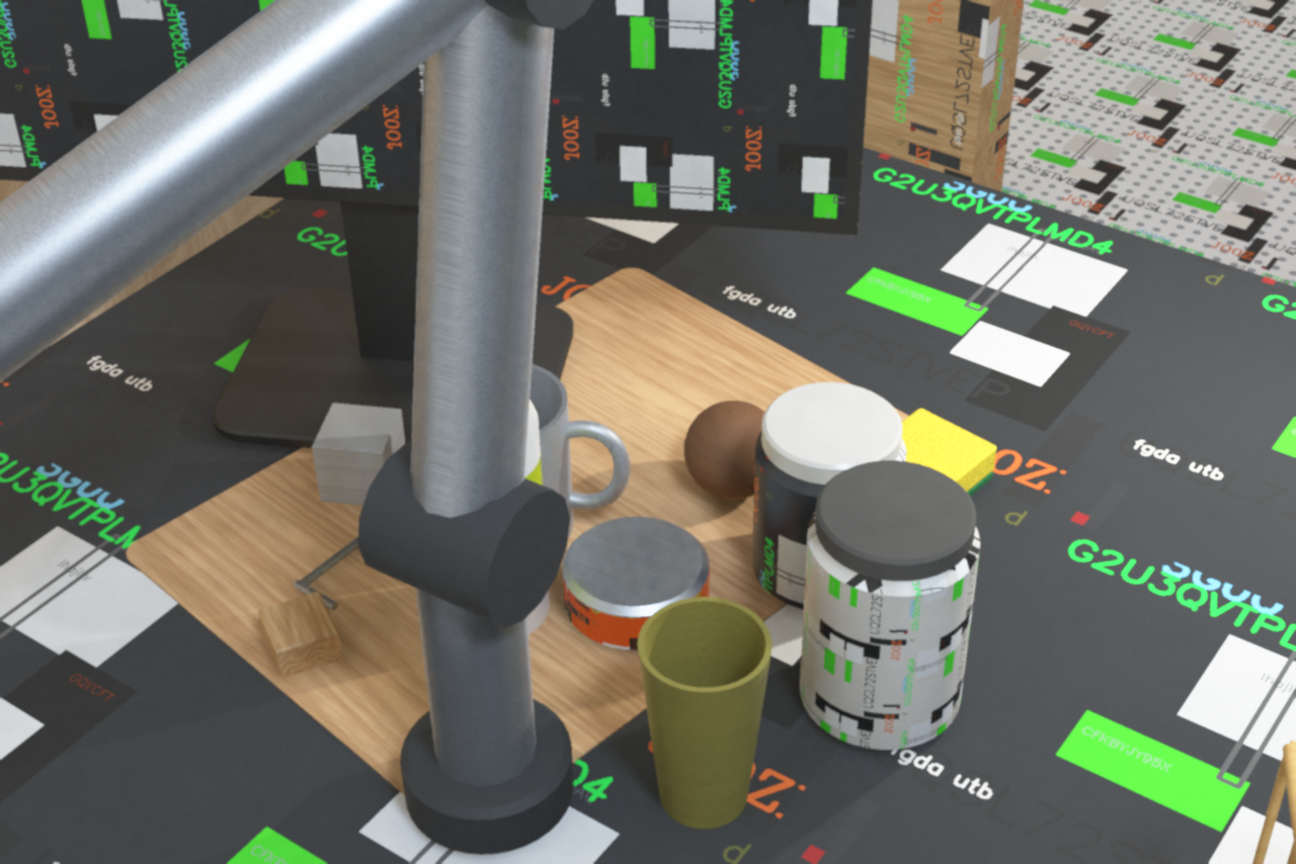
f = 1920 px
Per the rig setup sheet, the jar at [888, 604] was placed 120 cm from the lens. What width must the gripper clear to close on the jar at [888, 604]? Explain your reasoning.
Depth ≈ 120.0 cm, as given
Opposite edges: (805, 594), (970, 615)
Size in the image = √((970 − 805)² + (615 − 594)²) = 166 px
Actual size = depth × size in the image / focal length = 120.0 × 166 / 1920 = 10.4 cm
